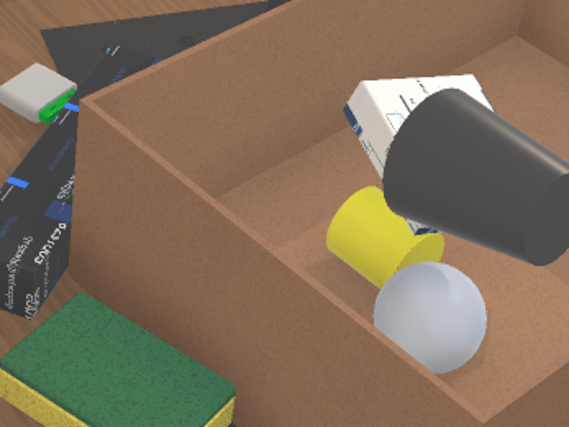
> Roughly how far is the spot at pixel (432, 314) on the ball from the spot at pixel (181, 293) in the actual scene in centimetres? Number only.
12.4
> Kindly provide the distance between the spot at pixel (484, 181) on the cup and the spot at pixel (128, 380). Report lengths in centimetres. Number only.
19.5
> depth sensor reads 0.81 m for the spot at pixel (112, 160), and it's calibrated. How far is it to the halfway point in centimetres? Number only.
40.5
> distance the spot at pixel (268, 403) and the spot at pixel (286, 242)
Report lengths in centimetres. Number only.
14.6
